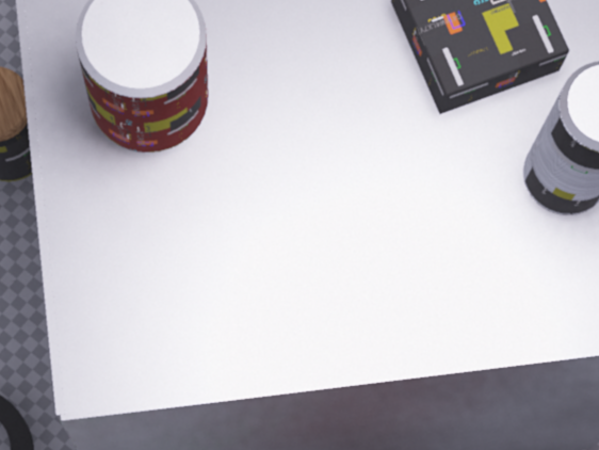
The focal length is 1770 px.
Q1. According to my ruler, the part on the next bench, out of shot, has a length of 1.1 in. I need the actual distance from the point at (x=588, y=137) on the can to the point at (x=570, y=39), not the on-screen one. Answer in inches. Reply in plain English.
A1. In the real scene, the point at (x=588, y=137) on the can and the point at (x=570, y=39) are separated by 6.8 in, point to point.

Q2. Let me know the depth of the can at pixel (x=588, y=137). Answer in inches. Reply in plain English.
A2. The distance from the camera to the can at pixel (x=588, y=137) is 37.8 in.

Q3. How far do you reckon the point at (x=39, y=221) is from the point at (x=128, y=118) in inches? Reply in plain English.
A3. The segment joining the point at (x=39, y=221) and the point at (x=128, y=118) has a length of 3.8 in.

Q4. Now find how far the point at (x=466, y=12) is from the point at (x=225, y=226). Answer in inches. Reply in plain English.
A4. The 3D distance between the point at (x=225, y=226) and the point at (x=466, y=12) comes to 7.7 in.

